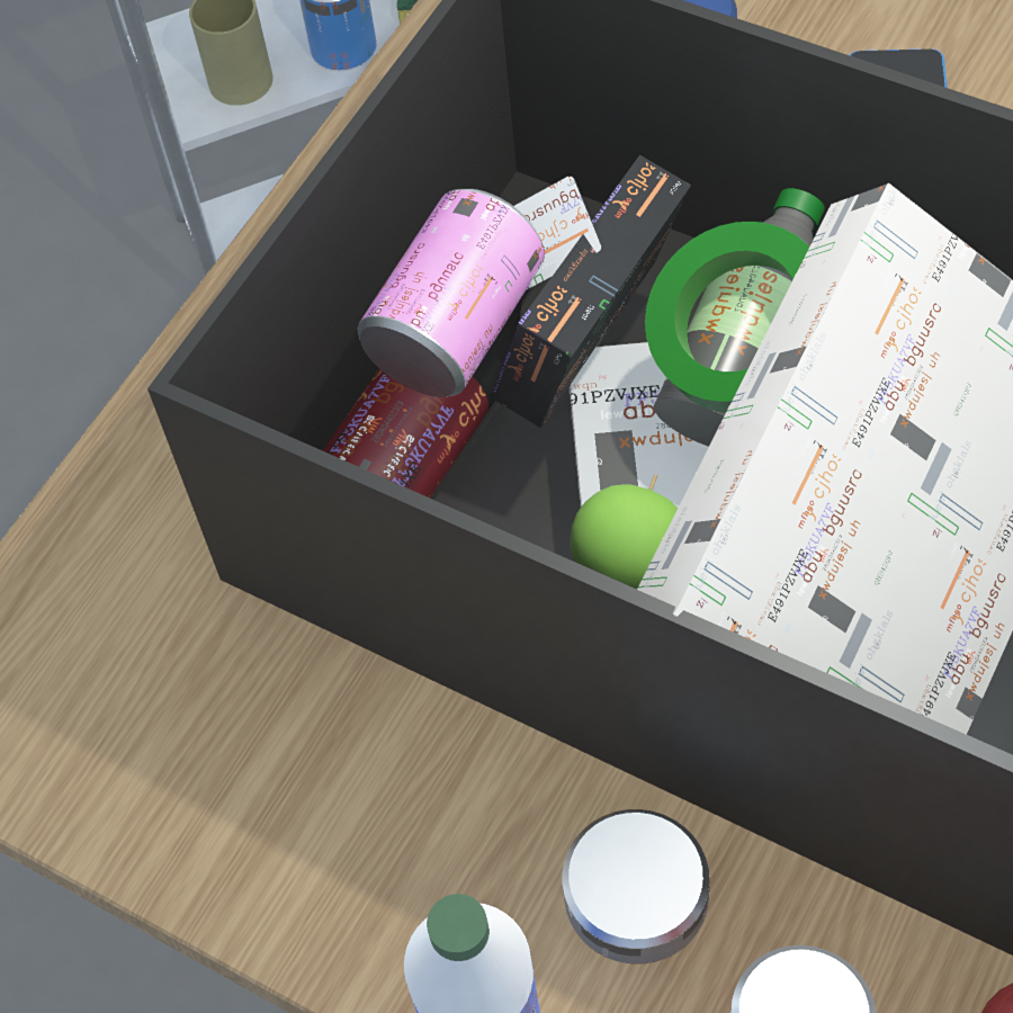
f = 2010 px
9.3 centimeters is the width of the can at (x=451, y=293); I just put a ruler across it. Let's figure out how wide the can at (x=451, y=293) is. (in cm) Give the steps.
Actual size ≈ 9.3 cm (from the question)
No estimate is needed, so the answer is 9.3 cm.
